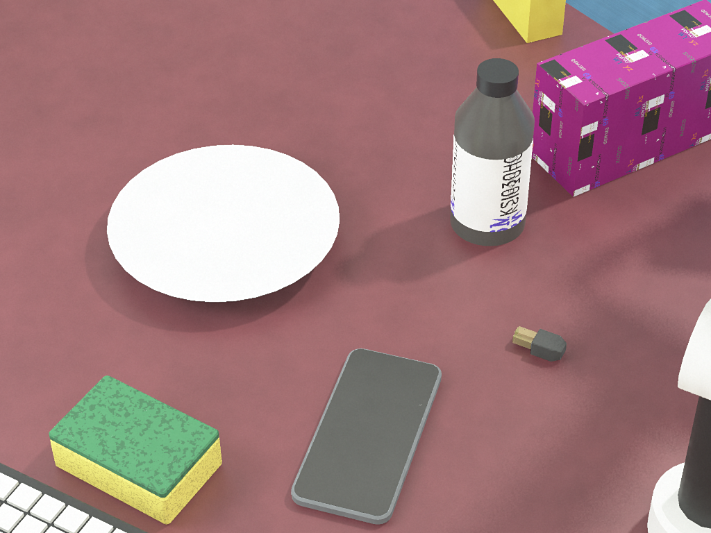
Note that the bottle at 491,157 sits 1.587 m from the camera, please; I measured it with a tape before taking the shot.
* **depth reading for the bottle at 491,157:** 1.587 m
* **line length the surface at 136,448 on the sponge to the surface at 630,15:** 1.305 m
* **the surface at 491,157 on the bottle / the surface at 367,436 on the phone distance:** 0.316 m
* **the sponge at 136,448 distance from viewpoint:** 1.418 m
